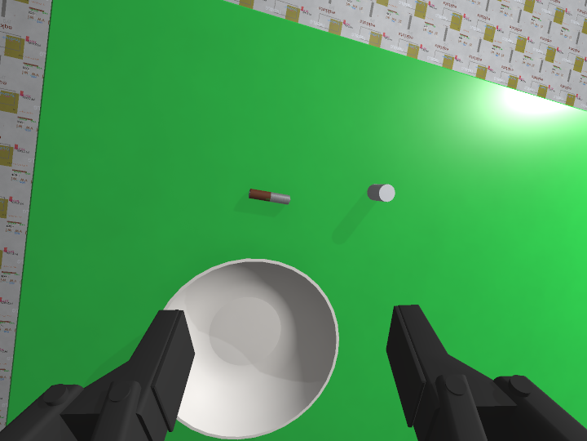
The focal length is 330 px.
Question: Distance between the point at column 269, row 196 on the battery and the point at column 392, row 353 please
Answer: 0.266 m

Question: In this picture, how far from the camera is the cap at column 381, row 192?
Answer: 0.365 m

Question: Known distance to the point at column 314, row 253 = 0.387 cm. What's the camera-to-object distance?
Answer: 0.387 cm can't be right. It looks like about 0.387 m.

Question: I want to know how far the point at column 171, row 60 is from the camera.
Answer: 0.329 m

